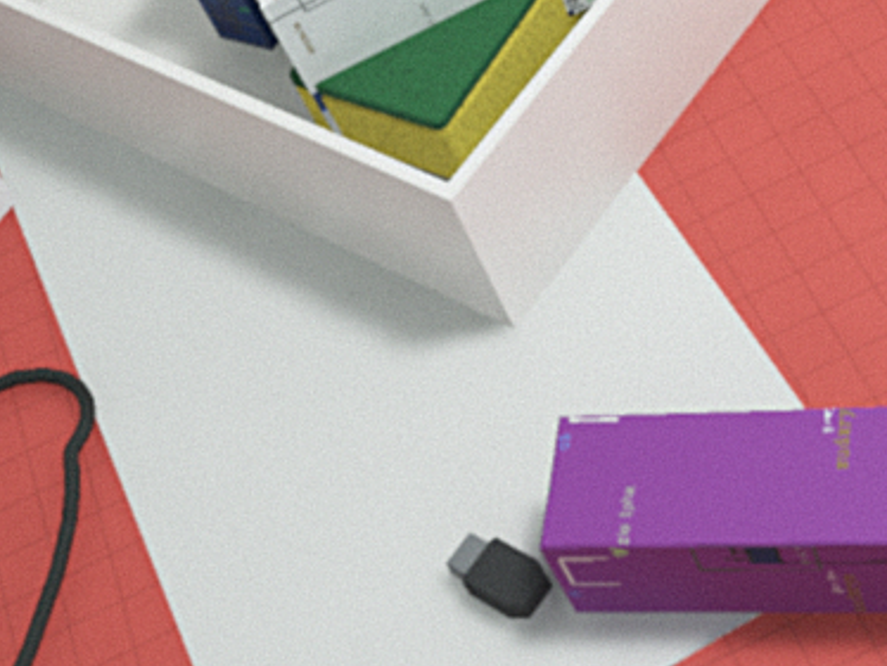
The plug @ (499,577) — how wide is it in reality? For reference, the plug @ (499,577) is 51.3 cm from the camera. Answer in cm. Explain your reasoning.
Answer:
Depth ≈ 51.3 cm (your figure)
Endpoints: (484, 600), (515, 547)
Apparent size = √((515 − 484)² + (600 − 547)²) = 61 px
Focal length ≈ 2040 px
True size = depth × apparent size ÷ focal length = 51.3 × 61 ÷ 2040 = 1.5 cm
